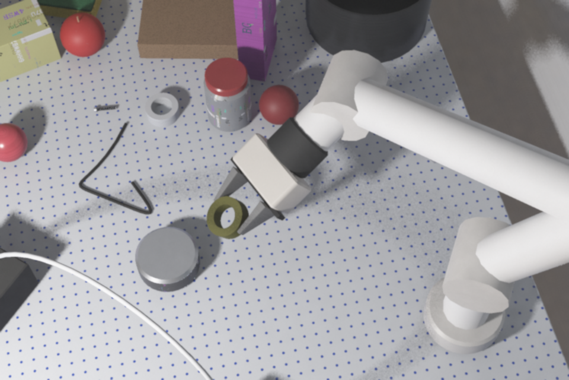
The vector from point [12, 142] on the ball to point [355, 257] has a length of 51 cm.
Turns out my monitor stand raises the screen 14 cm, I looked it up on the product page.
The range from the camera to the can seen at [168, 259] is 124 cm.
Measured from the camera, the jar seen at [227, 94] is 130 cm away.
